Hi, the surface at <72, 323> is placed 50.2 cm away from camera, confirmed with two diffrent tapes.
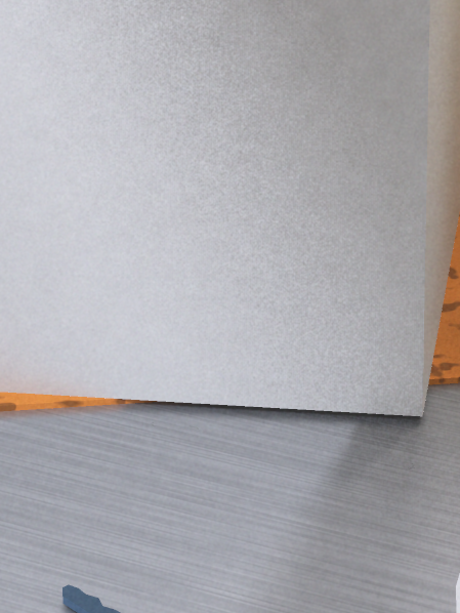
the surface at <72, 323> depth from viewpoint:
50.2 cm
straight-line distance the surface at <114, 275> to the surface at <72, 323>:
1.7 cm
